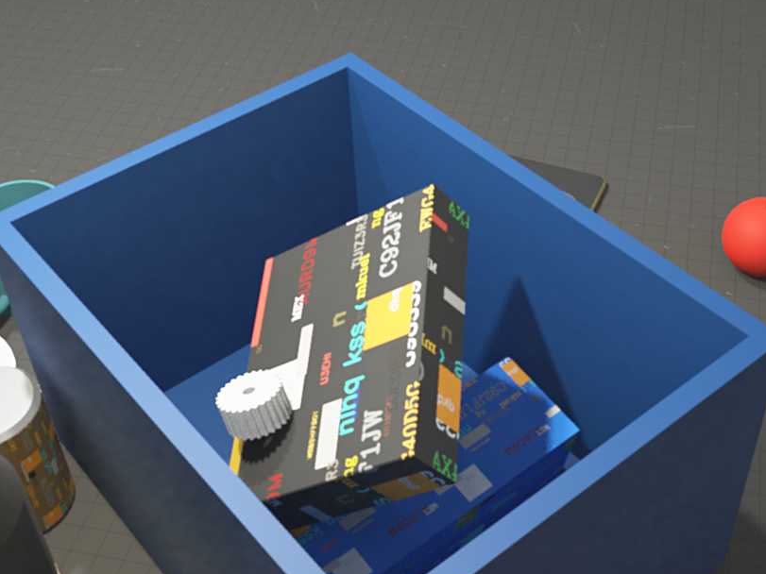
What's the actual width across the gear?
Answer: About 4 centimeters
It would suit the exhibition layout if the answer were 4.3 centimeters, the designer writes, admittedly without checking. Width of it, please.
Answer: About 4 centimeters
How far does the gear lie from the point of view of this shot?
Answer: About 67.9 centimeters
